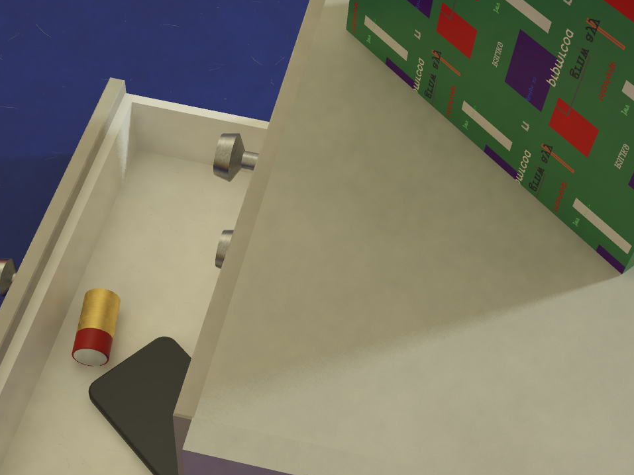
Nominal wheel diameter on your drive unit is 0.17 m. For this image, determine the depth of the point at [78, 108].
approx. 0.9 m
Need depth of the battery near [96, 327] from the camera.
approx. 0.72 m
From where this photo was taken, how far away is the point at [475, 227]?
approx. 0.49 m
